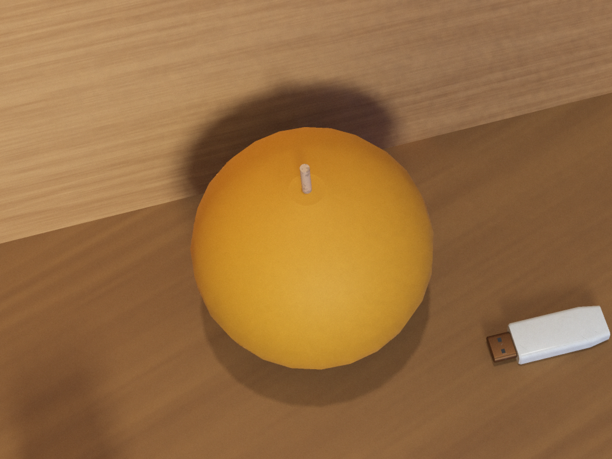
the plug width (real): 0.5 in.
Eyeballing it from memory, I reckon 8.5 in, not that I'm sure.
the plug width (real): 0.5 in.
